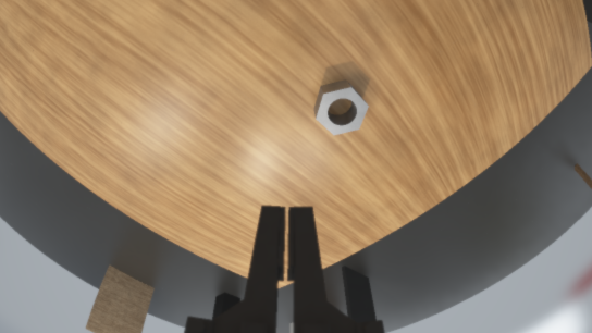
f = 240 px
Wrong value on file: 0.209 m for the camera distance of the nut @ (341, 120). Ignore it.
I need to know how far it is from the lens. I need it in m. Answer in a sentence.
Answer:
I'd say 0.205 m.
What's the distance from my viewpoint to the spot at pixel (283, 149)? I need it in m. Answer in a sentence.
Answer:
The camera is 0.235 m from the spot at pixel (283, 149).
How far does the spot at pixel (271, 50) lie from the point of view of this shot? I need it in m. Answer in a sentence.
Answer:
Its depth is about 0.178 m.
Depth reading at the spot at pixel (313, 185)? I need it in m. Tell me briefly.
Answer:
About 0.264 m from the camera.
